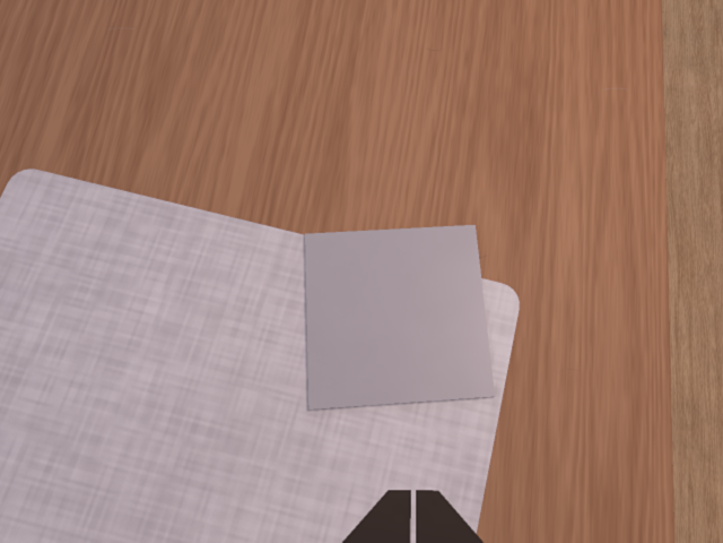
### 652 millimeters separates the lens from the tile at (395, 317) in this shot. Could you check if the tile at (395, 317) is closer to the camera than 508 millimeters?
nope

